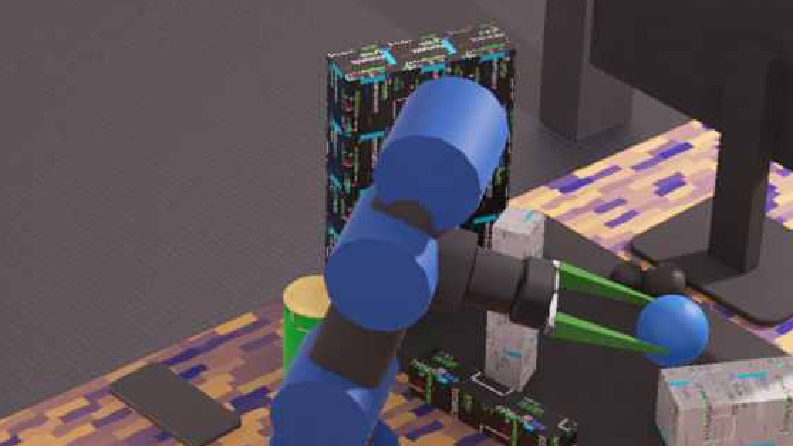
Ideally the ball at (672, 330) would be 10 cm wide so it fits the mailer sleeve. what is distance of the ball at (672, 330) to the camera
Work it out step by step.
True size: about 6.4 cm
Opposite edges: (637, 330), (707, 330)
Size in pixels = 707 - 637 = 70 px
Focal length: about 2710 px
Distance = focal length * true size / size in pixels = 2710 * 6.4 / 70 = 247.8 cm
